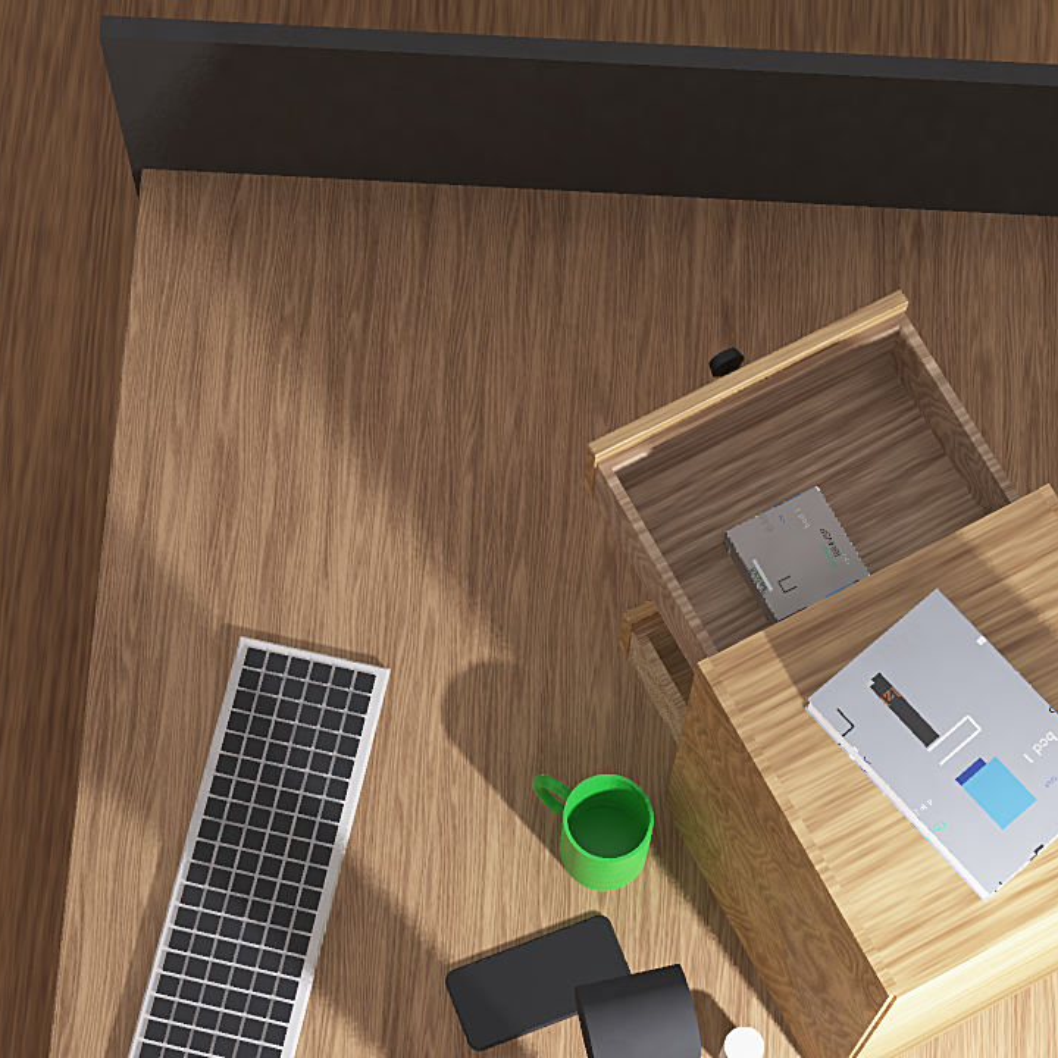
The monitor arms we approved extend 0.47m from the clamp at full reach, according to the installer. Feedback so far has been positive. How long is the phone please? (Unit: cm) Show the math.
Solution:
Depth ≈ 247.8 cm
Opposite edges: (458, 1014), (623, 951)
Apparent size = √((623 - 458)² + (1014 - 951)²) = 177 px
Focal length ≈ 3040 px
Real size = depth · apparent size / focal length = 247.8 · 177 / 3040 = 14.4 cm
